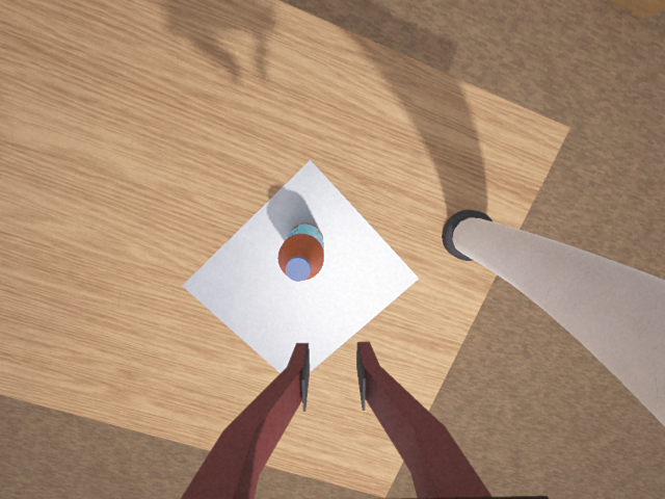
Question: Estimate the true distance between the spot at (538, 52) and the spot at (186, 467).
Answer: 250.6 cm

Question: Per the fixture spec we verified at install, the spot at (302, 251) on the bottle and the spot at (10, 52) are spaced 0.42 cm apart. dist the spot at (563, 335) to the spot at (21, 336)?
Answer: 196.1 cm

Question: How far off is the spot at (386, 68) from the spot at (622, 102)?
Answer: 139.6 cm

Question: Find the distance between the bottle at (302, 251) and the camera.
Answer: 40 cm

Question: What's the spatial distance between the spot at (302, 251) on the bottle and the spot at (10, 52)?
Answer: I think there's been a mix-up: it looks like 55.3 cm, not 0.42 cm.

